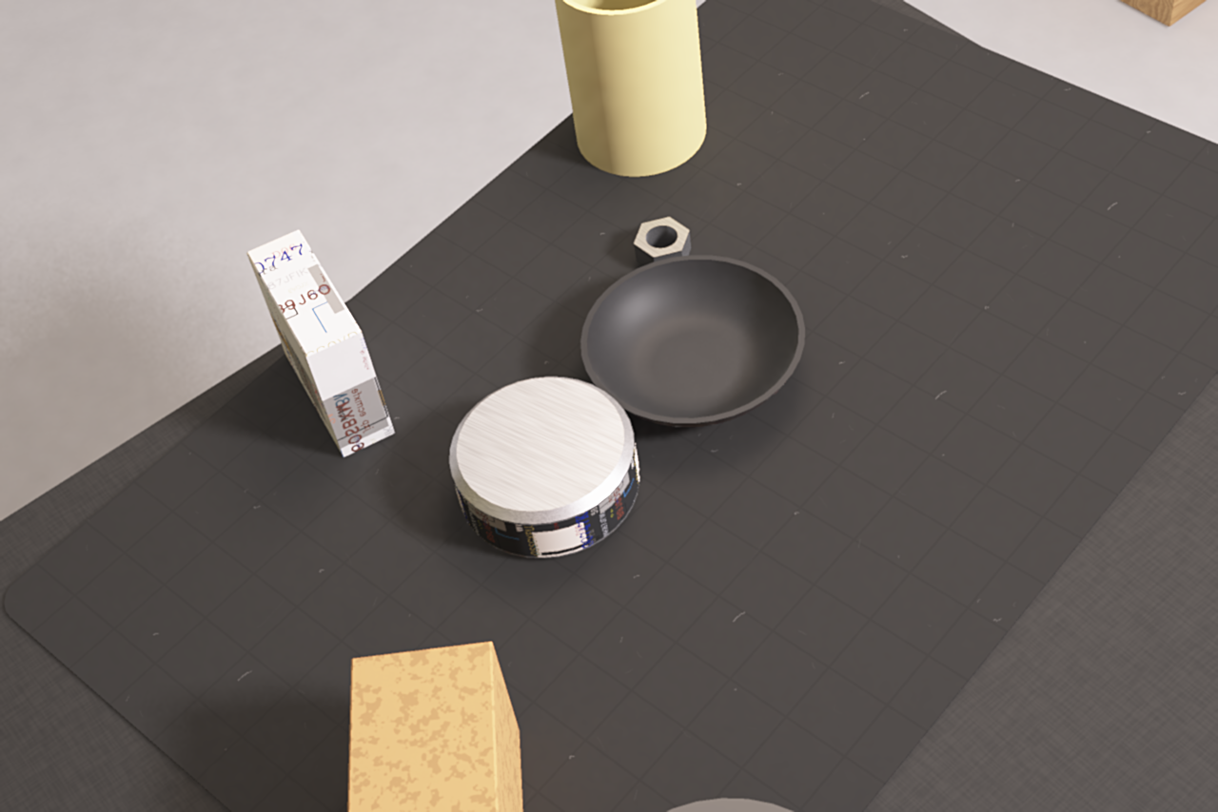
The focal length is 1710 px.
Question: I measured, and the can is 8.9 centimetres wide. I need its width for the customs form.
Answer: 8.9 centimetres

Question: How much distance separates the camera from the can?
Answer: approx. 82.5 centimetres

